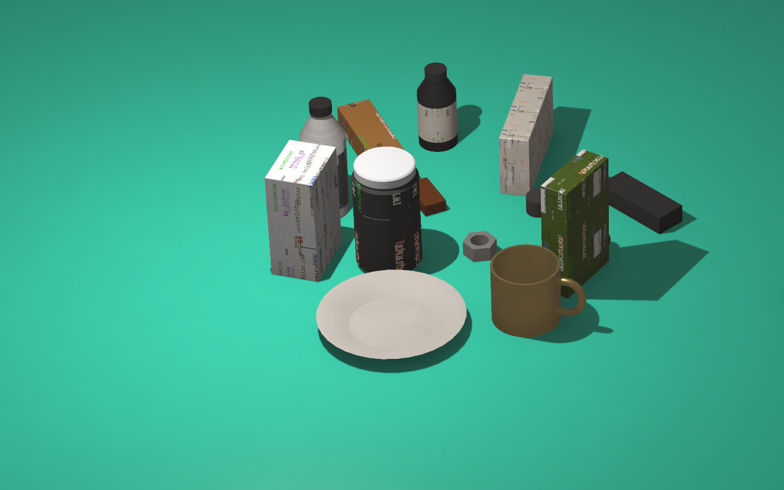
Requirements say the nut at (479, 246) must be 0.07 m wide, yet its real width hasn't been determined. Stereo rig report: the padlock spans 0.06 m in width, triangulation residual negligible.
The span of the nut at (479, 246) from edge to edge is 0.04 m.
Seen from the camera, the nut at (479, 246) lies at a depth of 4.51 m.
